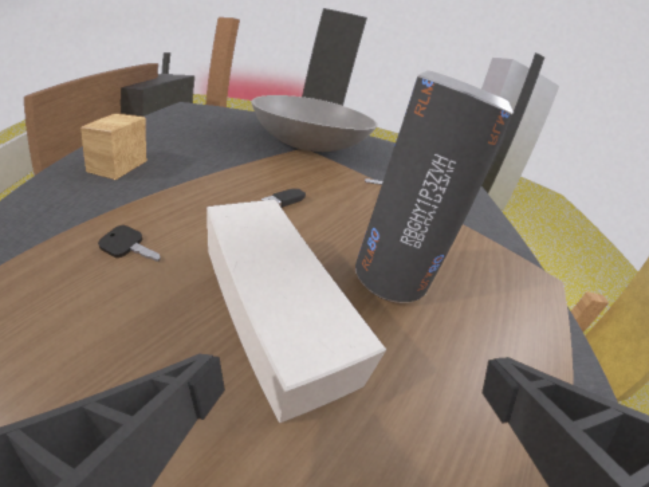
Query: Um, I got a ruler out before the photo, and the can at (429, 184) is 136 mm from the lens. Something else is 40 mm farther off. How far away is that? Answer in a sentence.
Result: That comes to 176 mm.
